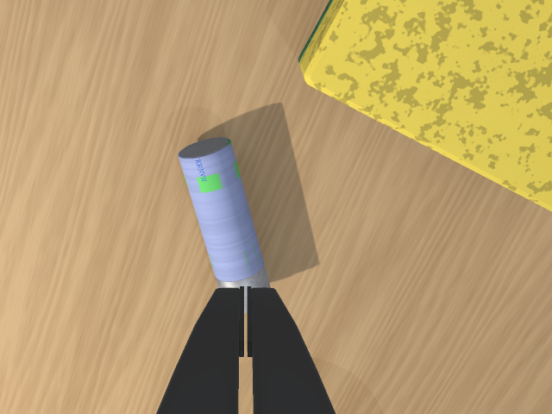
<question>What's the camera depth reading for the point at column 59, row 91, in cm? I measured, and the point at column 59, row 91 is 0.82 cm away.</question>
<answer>Roughly 25 cm. The 0.82 cm figure must have the wrong number or unit.</answer>
